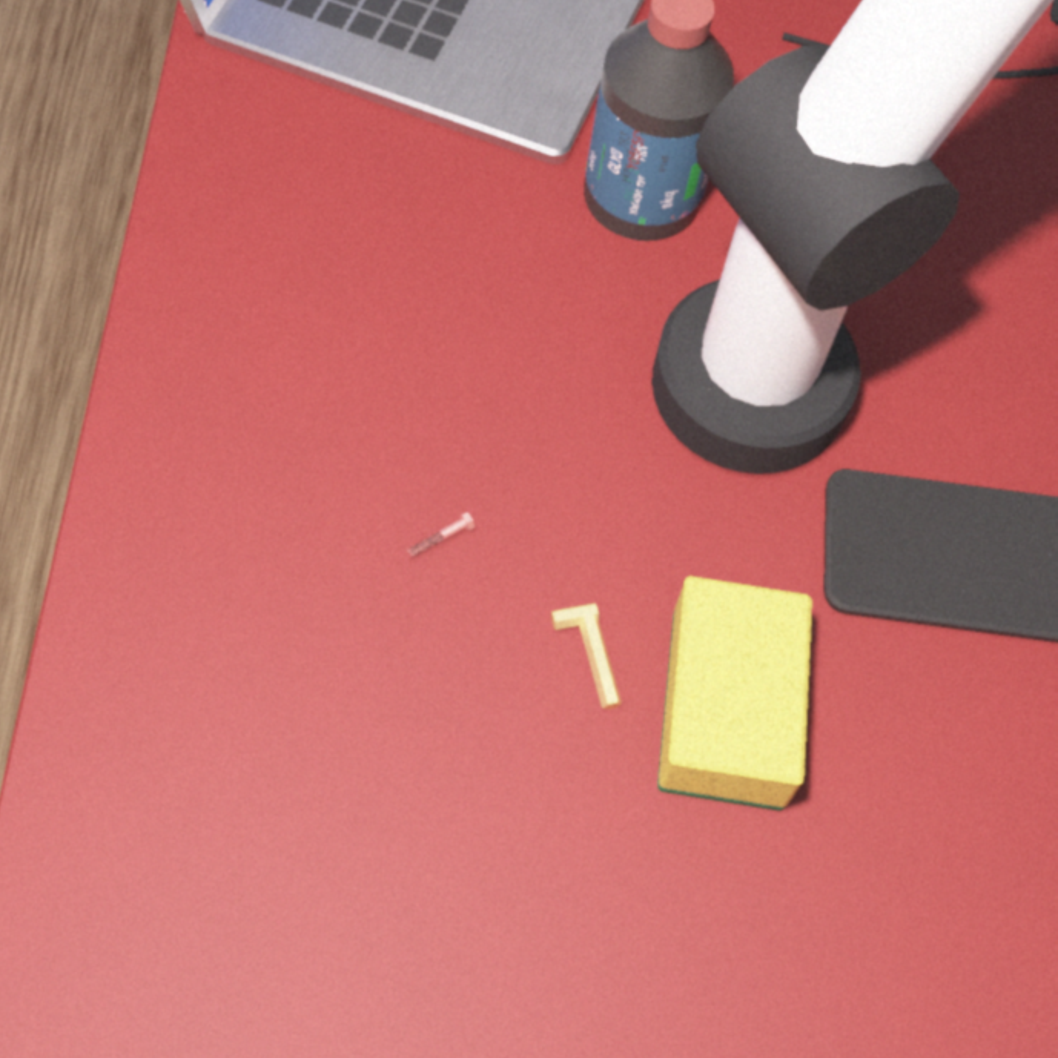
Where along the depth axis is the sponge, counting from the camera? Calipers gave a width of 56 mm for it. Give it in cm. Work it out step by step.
Physical size ≈ 5.6 cm (your figure)
Opposite edges: (667, 688), (805, 700)
Apparent size = √((805 - 667)² + (700 - 688)²) = 139 px
Focal length ≈ 1720 px
Distance from the camera = focal length · physical size / apparent size = 1720 · 5.6 / 139 = 69.3 cm
